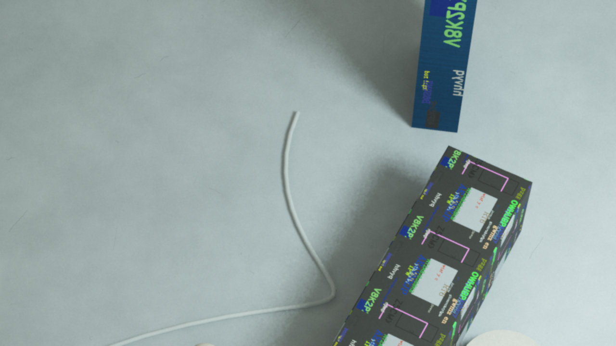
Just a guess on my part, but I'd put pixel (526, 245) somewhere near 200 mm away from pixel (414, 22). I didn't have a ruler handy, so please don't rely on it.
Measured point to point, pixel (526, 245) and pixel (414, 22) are 218 mm apart.
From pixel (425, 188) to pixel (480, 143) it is 119 mm.
